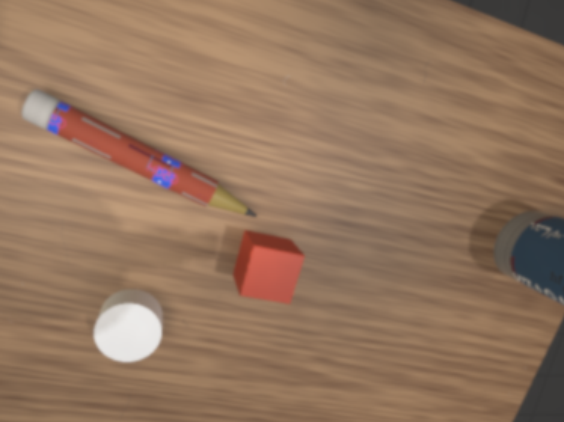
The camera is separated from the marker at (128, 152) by 7.9 in.
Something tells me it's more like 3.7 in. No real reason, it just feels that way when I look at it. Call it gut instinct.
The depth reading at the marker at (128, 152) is 7.9 in.
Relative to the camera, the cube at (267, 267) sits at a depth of 8.7 in.
